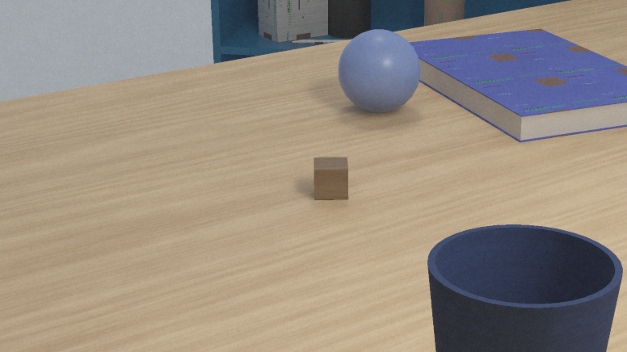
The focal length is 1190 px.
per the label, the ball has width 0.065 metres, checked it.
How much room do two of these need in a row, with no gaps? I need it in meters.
0.13 metres
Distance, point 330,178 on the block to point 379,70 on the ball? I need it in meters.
0.17 metres
